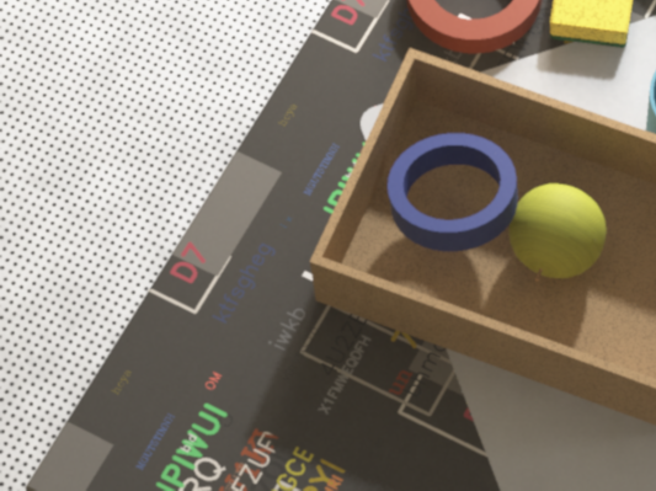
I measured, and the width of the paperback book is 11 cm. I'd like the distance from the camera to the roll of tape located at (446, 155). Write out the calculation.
True size ~ 9.9 cm
Endpoints: (388, 191), (516, 191)
Apparent size = 516 - 388 = 128 px
Focal length ~ 2790 px
Distance from the camera = focal length * true size / apparent size = 2790 * 9.9 / 128 = 215.8 cm
